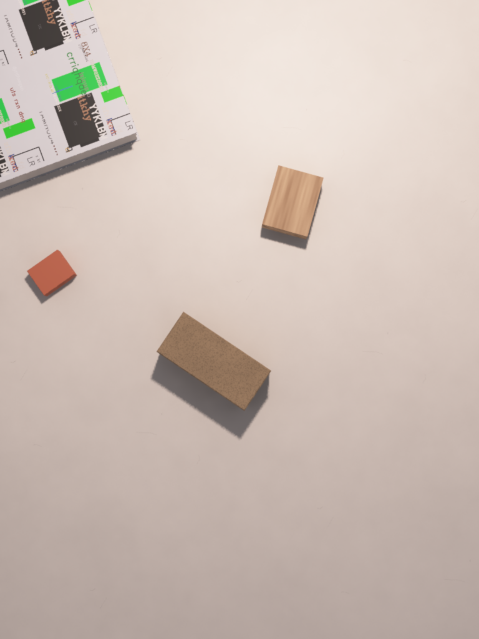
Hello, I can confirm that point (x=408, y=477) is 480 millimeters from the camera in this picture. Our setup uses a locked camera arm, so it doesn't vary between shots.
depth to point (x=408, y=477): 480 millimeters
